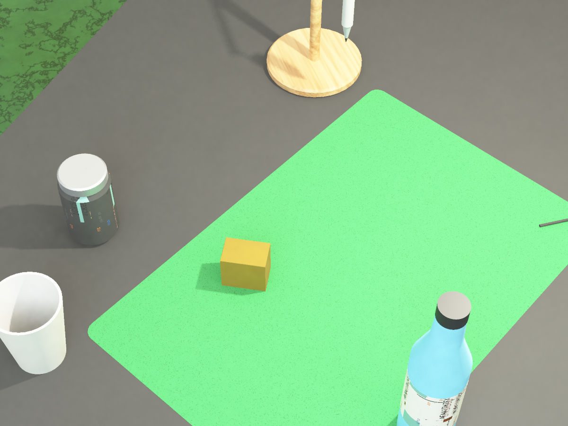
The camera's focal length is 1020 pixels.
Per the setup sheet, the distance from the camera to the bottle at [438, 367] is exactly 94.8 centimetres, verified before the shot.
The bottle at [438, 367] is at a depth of 94.8 centimetres.
